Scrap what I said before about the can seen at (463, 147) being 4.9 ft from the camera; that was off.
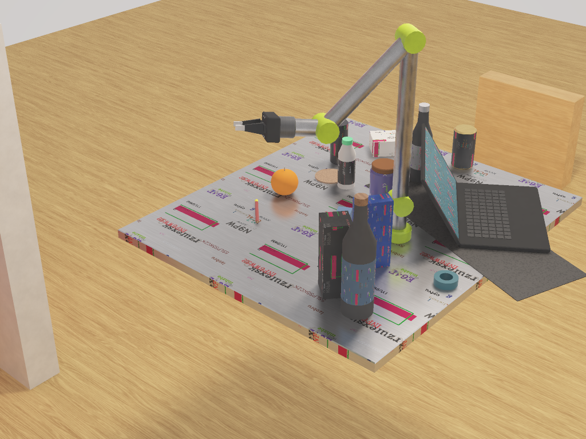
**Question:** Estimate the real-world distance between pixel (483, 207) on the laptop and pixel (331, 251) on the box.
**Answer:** About 2 ft apart.

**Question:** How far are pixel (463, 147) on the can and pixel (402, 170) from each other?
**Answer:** Around 1.6 ft.

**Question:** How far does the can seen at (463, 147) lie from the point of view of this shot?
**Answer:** Depth: 8.8 ft.

